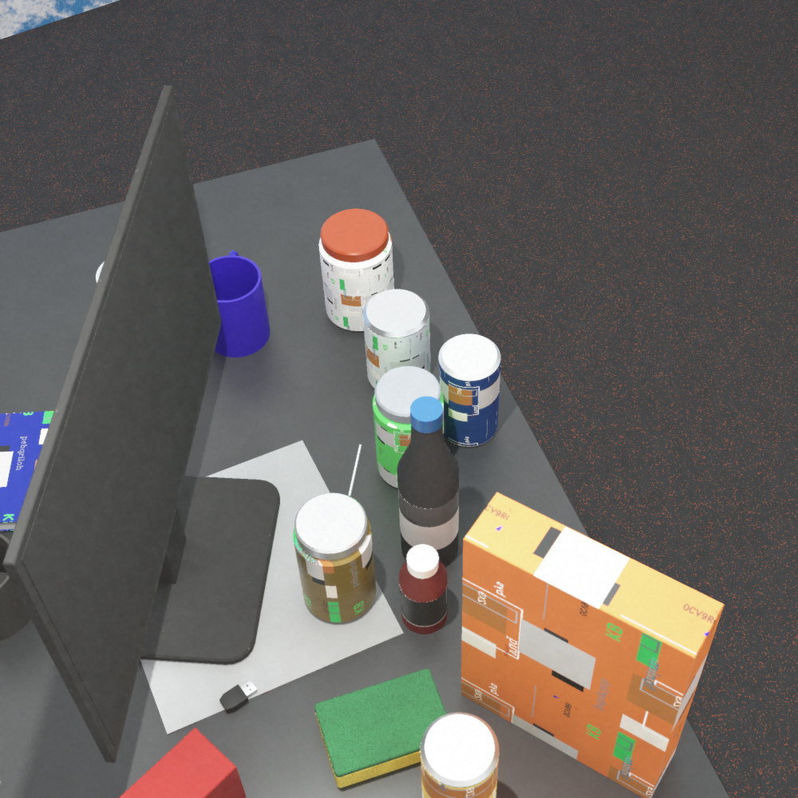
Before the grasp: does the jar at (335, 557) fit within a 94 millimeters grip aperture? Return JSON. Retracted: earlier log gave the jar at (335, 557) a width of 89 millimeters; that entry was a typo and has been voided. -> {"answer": true}
